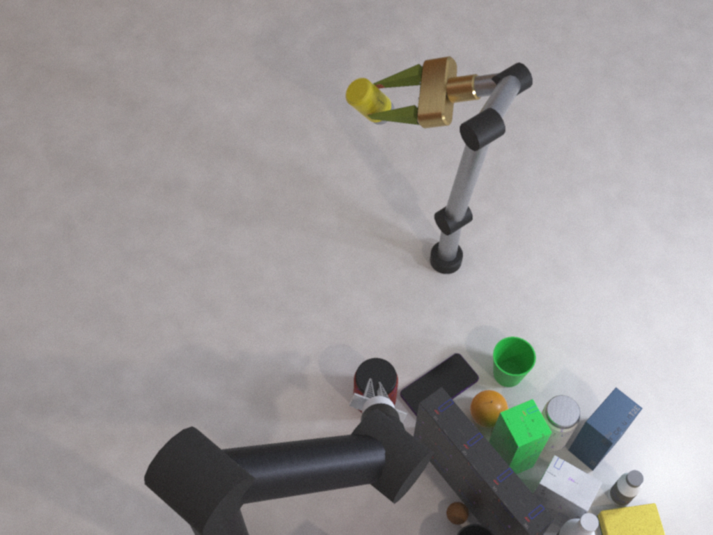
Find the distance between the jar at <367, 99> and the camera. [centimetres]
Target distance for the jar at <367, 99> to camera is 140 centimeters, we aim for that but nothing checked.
The depth is 194 centimeters.
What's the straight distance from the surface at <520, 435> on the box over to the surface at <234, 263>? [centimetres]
About 76 centimeters apart.
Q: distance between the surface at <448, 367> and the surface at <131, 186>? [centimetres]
Around 85 centimeters.
